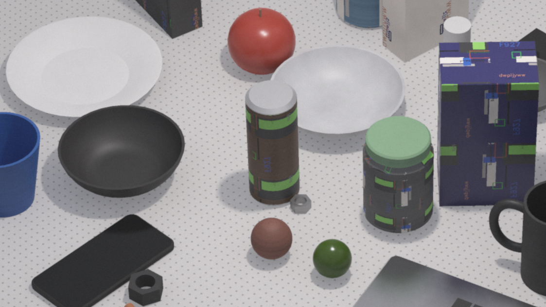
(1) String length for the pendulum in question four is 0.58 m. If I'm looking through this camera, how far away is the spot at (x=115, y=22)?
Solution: Approx. 3 m
